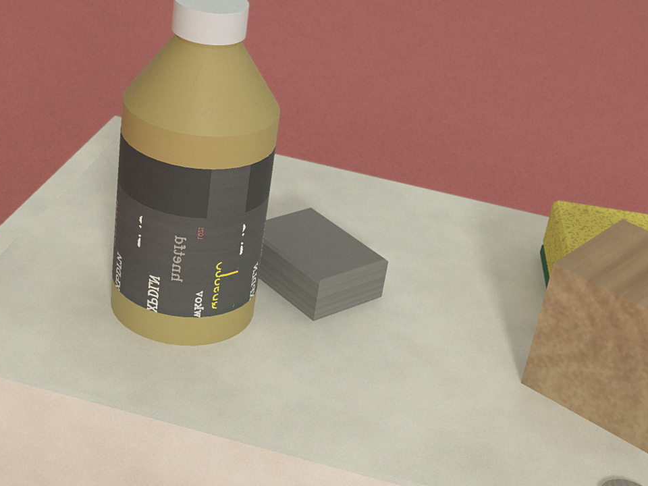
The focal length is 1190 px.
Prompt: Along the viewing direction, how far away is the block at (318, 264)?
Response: Roughly 0.548 m.

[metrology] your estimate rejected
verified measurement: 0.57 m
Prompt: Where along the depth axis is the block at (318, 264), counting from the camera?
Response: 0.57 m.

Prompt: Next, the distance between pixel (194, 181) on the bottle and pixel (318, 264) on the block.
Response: Roughly 0.097 m.

